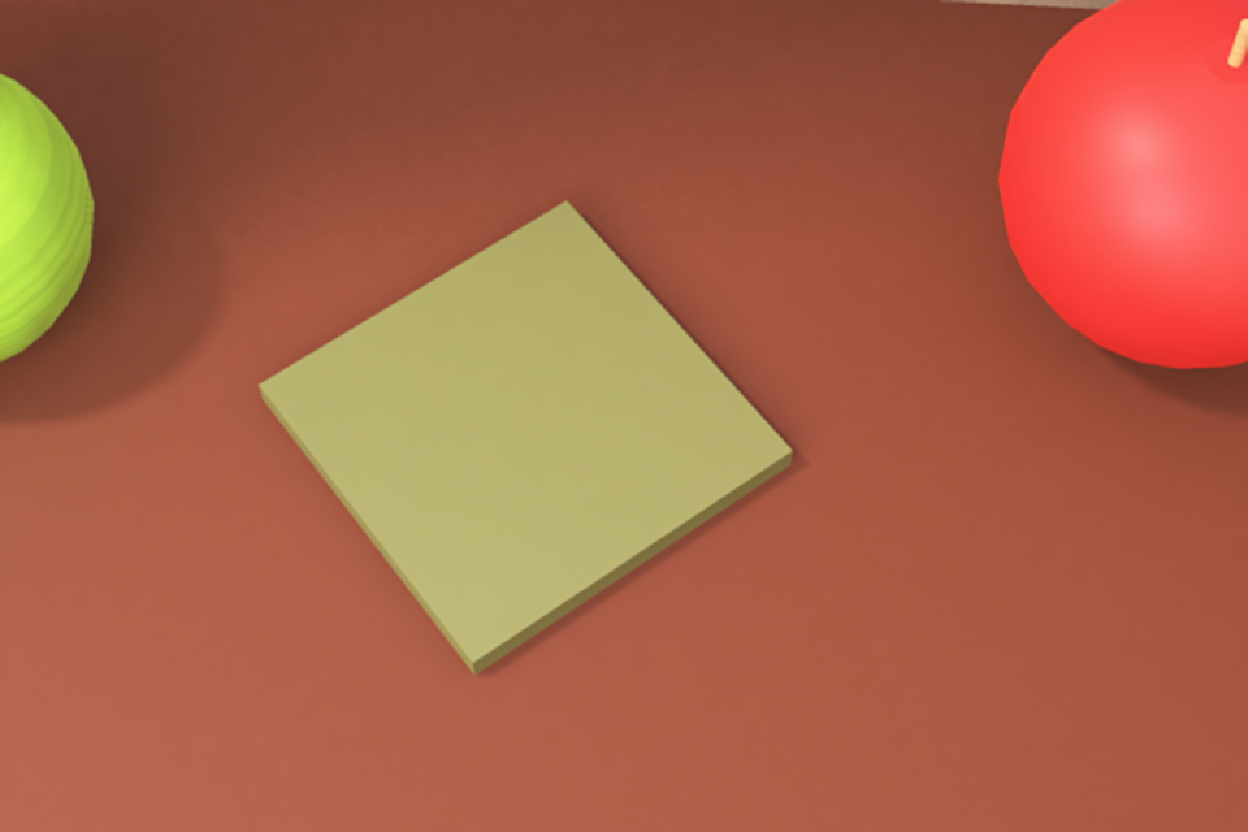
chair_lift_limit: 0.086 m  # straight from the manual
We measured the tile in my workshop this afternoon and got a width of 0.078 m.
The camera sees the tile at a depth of 0.442 m.
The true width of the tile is 0.078 m.
